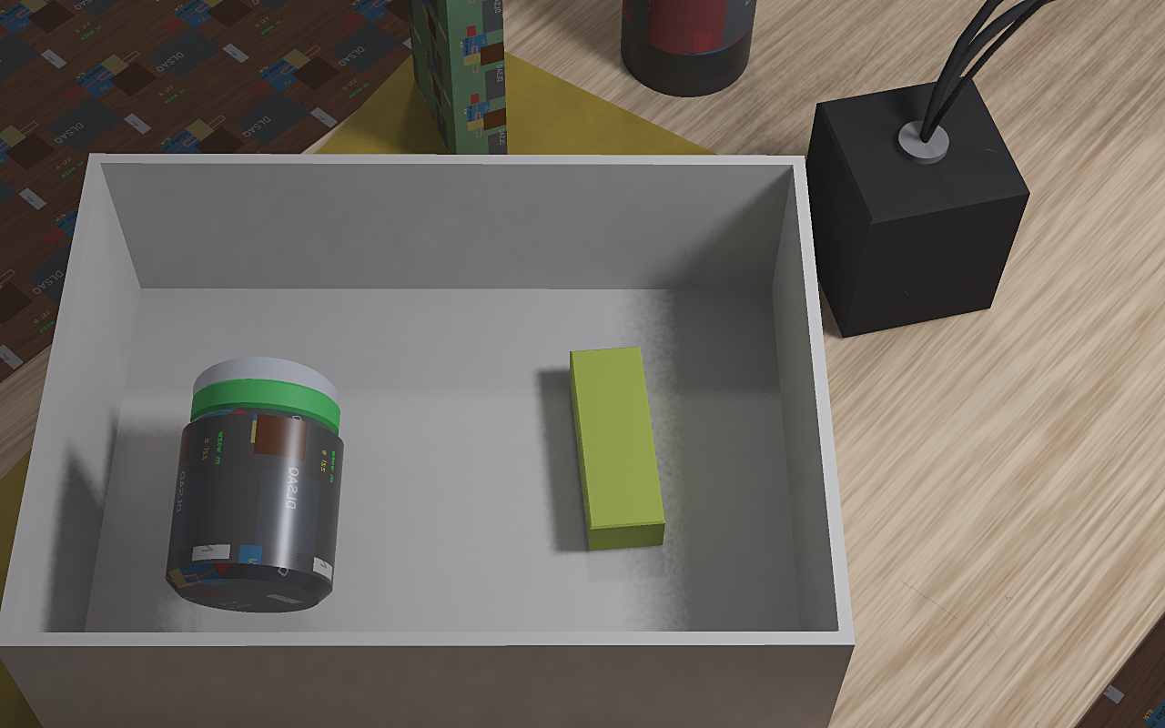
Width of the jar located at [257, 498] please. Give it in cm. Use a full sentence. The span of the jar located at [257, 498] from edge to edge is 7.8 centimetres.
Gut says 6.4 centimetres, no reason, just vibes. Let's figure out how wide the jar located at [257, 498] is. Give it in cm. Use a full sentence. The physical width of the jar located at [257, 498] comes out to 7.8 centimetres.
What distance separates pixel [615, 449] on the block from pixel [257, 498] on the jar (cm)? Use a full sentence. The Euclidean distance from pixel [615, 449] on the block to pixel [257, 498] on the jar measures 23.1 centimetres.
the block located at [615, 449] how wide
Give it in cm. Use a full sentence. The block located at [615, 449] has a width of 4.3 centimetres.
